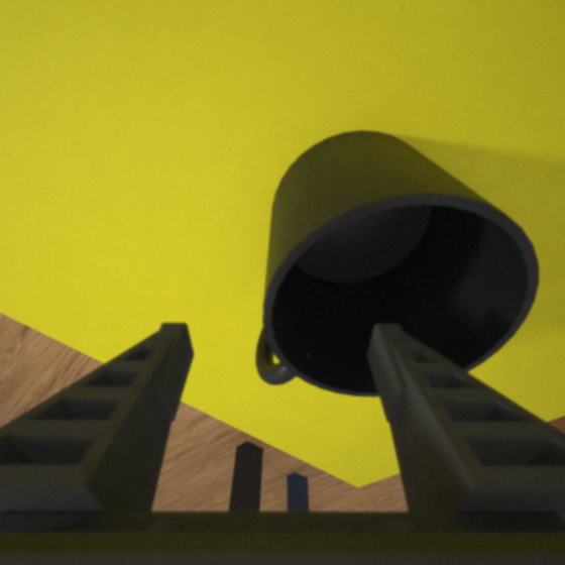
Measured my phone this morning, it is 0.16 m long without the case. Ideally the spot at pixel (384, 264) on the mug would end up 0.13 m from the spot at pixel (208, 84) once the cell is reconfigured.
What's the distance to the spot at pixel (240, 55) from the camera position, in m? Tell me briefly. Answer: The spot at pixel (240, 55) sits about 0.126 m away.
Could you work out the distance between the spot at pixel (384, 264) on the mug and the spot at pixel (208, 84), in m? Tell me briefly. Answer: About 0.128 m apart.
